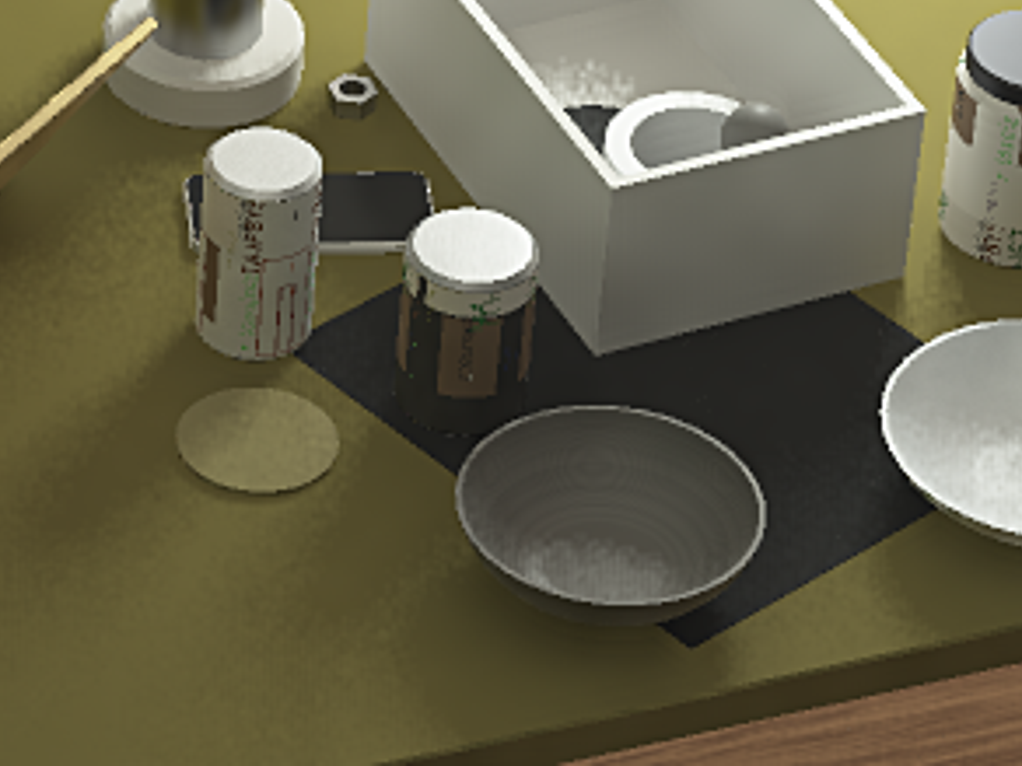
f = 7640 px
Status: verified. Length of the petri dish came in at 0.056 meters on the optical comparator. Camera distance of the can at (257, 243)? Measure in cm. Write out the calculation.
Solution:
True size ~ 6.5 cm
Endpoints: (199, 241), (315, 248)
Apparent size = sqrt((315 - 199)**2 + (248 - 241)**2) = 116 px
Depth = focal length * true size / apparent size = 7640 * 6.5 / 116 = 428.1 cm
